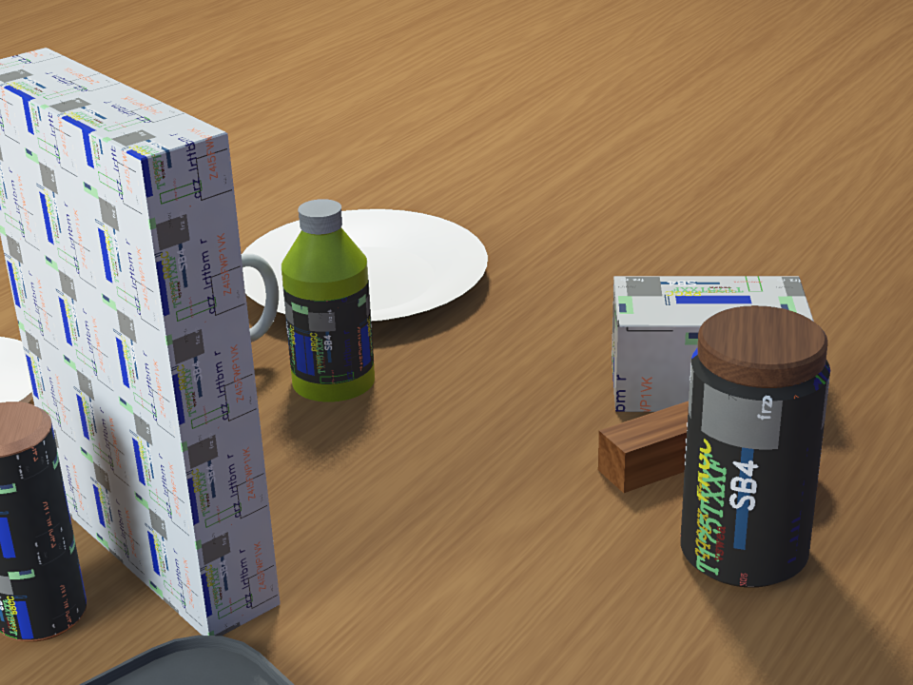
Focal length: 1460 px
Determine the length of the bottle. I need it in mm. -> 146mm or so.
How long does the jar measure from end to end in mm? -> 164mm or so.
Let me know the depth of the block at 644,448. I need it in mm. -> It's 935mm away.
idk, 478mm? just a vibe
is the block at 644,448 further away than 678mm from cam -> Yep
